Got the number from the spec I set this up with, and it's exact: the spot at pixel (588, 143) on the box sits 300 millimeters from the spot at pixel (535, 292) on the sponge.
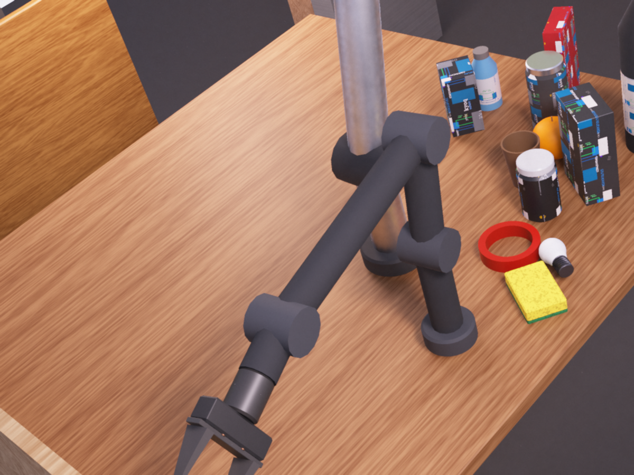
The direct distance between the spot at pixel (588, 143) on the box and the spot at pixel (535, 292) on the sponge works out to 300 millimeters.
